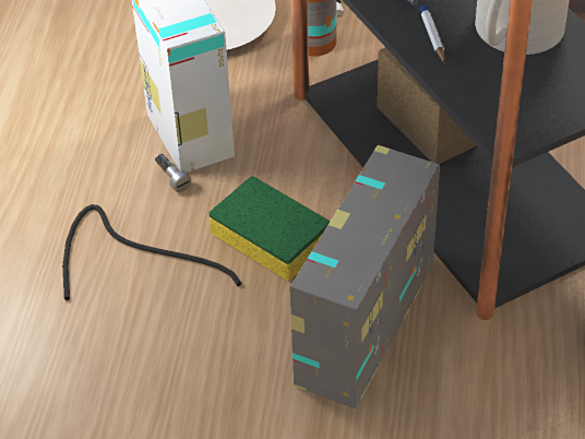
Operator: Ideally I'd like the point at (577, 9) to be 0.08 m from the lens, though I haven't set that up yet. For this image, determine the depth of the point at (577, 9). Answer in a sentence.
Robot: The scene depth at the point at (577, 9) is 1.76 m.
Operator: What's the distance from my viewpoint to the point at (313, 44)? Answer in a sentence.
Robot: In camera coordinates, the point at (313, 44) has a depth of 1.71 m.
